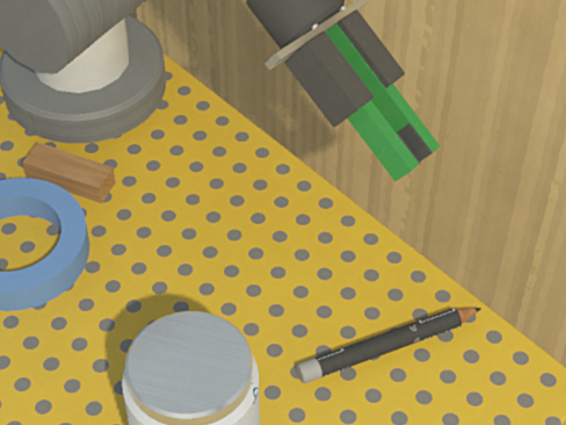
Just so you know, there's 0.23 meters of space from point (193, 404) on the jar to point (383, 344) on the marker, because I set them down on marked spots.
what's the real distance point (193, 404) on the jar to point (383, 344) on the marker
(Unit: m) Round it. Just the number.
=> 0.23
